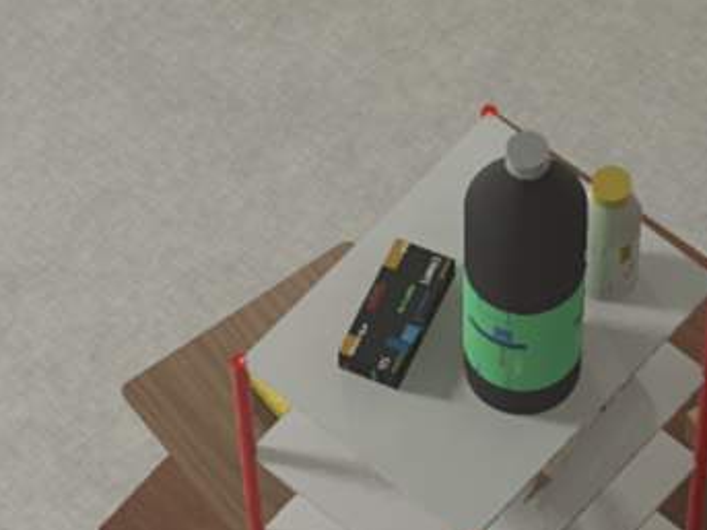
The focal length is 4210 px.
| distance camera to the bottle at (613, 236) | 10.2 ft |
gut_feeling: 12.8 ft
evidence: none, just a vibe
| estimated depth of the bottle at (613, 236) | 10.2 ft |
